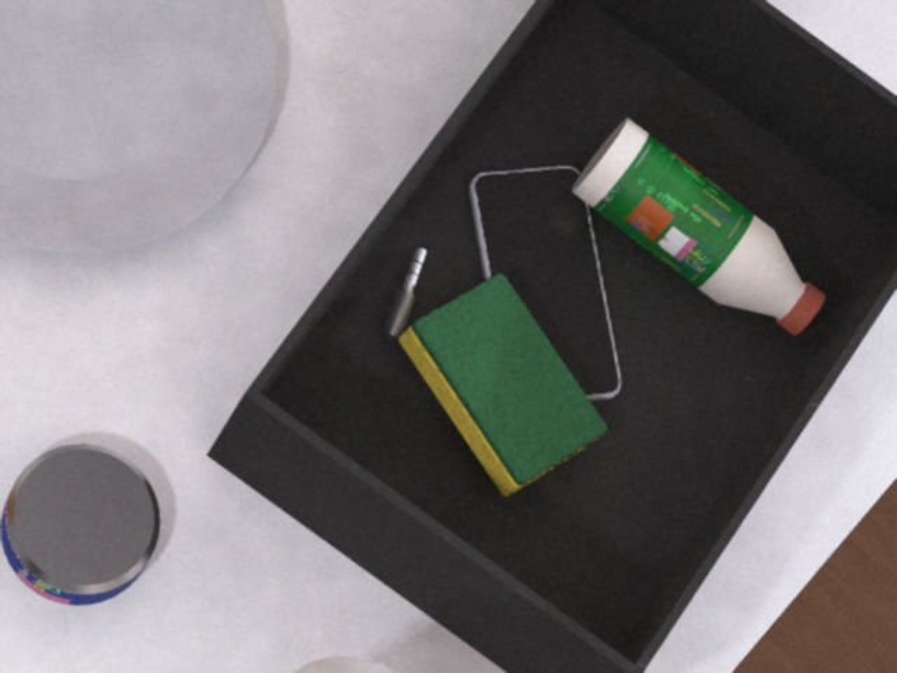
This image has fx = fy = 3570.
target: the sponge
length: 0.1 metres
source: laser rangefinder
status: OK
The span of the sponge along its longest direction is 0.1 metres.
